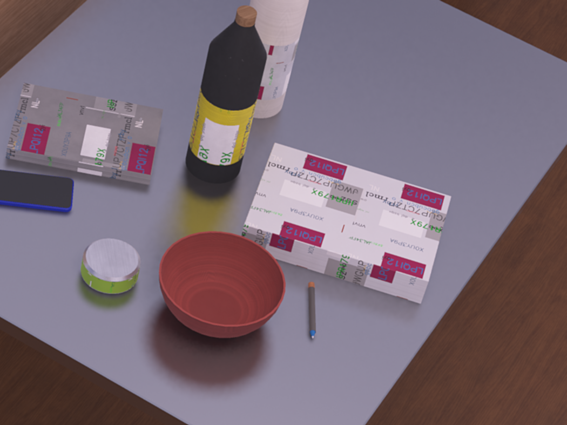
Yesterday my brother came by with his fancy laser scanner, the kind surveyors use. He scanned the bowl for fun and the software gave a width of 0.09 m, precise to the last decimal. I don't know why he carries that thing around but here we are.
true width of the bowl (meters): 0.09
